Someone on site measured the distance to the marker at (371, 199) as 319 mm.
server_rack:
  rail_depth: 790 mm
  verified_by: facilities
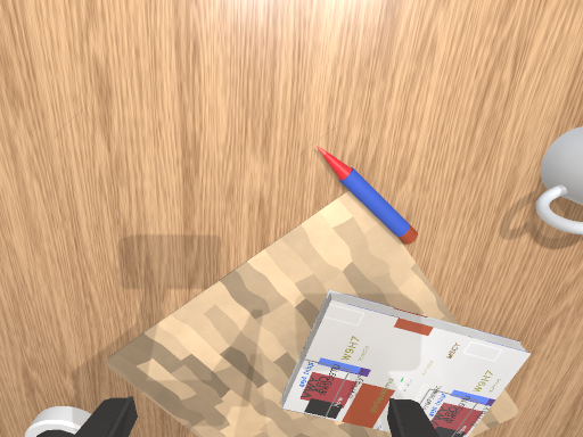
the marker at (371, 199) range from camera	319 mm.
